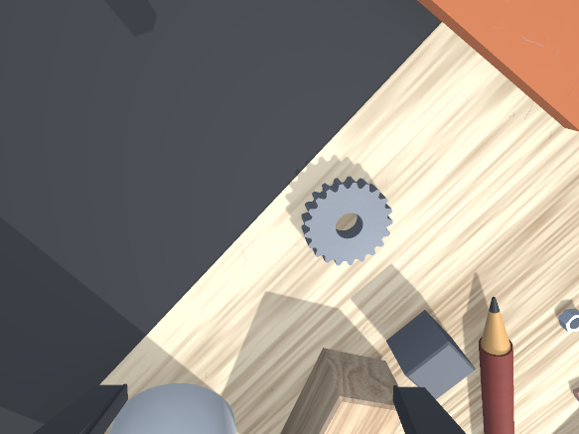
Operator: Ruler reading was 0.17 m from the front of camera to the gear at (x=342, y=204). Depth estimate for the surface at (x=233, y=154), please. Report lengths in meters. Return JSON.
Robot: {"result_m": 0.16}
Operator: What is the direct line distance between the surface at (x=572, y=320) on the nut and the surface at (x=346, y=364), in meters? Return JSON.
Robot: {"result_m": 0.13}
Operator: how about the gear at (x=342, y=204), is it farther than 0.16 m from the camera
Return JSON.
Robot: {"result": true}
